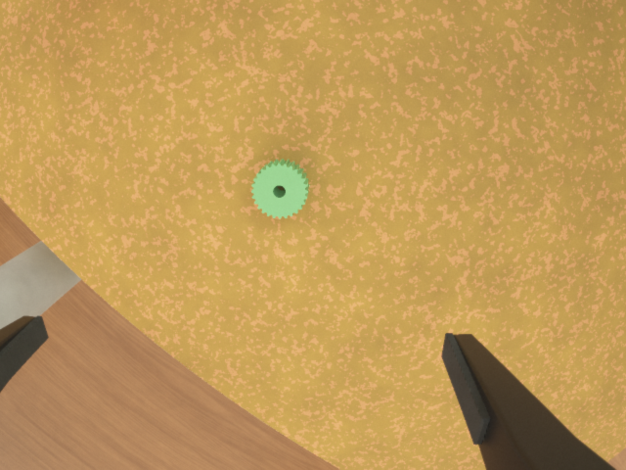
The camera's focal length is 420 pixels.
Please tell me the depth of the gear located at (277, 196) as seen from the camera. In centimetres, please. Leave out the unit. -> 28
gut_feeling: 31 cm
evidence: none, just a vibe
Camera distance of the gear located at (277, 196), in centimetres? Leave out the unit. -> 28
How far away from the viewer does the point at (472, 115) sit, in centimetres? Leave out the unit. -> 27
